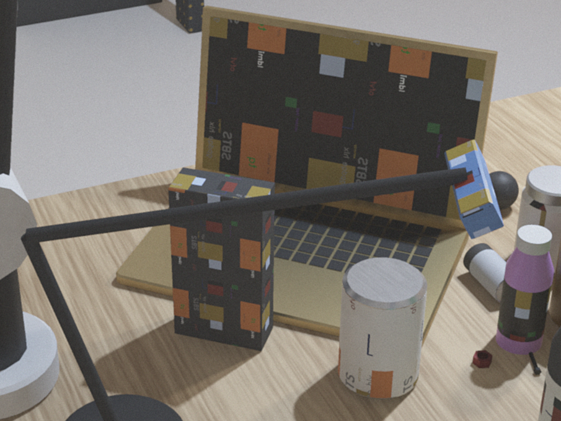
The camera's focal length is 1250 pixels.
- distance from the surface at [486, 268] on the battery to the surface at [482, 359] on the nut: 11.2 cm.
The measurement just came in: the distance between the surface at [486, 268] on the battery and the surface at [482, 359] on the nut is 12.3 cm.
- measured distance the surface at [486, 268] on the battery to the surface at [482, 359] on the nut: 12.3 cm.
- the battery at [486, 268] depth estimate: 137.8 cm.
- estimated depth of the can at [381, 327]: 118.7 cm.
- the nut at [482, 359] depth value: 129.6 cm.
